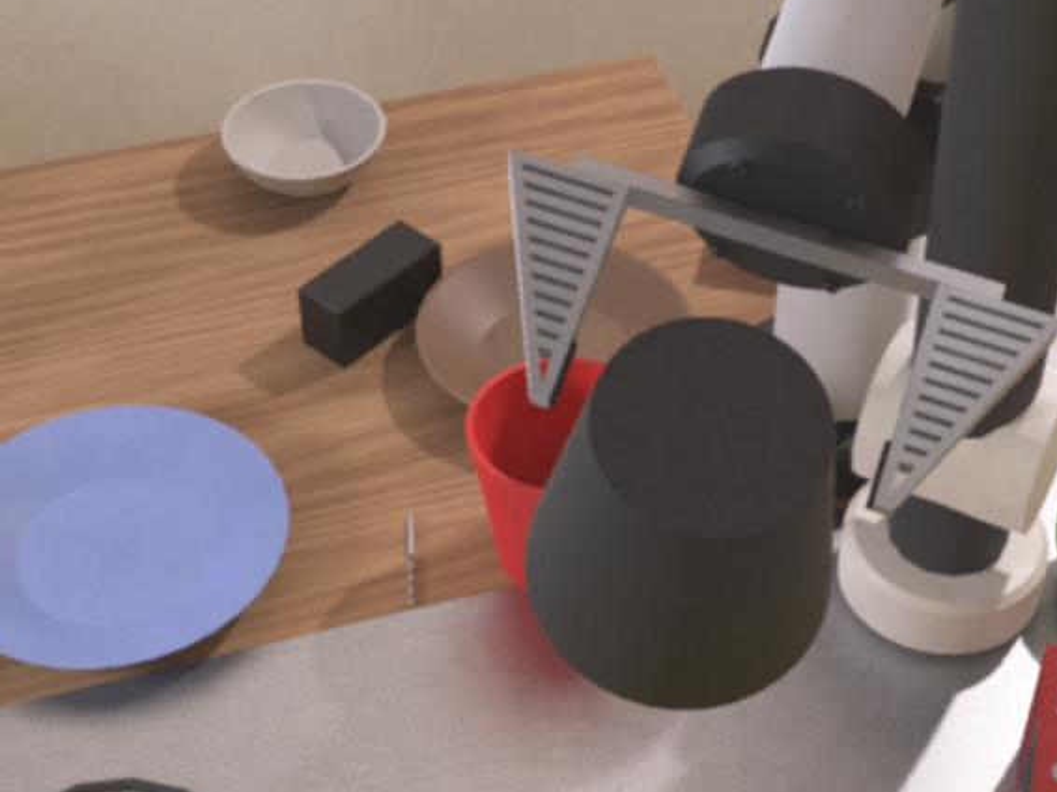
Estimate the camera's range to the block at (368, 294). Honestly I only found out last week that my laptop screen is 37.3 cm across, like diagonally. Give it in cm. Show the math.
True span ≈ 4.8 cm
Edges: (346, 257), (397, 330)
Apparent span = √((397 - 346)² + (330 - 257)²) = 89 px
Focal length ≈ 2110 px
Distance from the camera = focal length × true span / apparent span = 2110 × 4.8 / 89 = 113.8 cm
